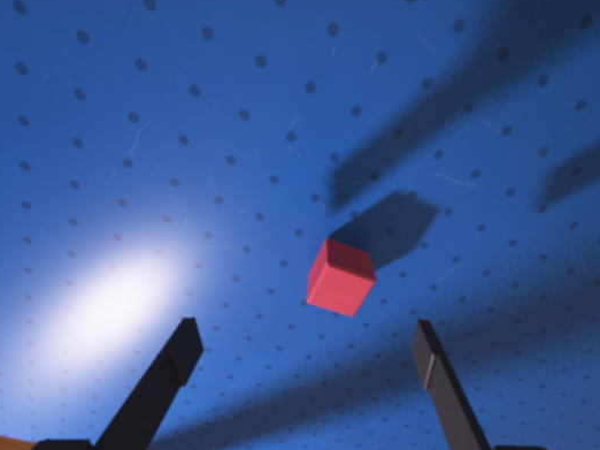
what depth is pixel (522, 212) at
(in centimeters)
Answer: 13.3
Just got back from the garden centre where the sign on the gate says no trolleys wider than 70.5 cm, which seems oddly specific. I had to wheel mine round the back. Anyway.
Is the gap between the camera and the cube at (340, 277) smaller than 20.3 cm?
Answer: Yes
